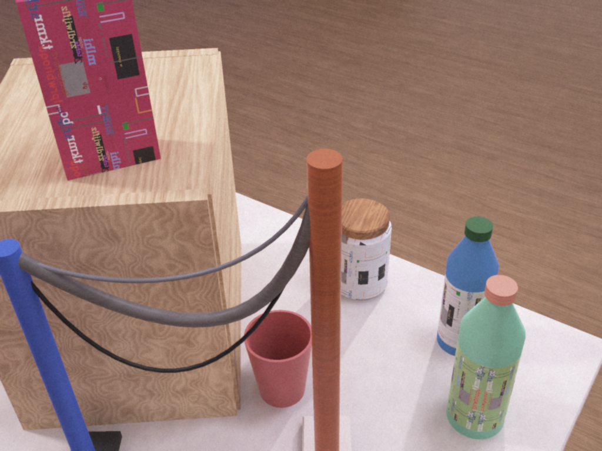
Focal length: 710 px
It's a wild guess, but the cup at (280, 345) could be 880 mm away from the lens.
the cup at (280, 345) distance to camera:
855 mm
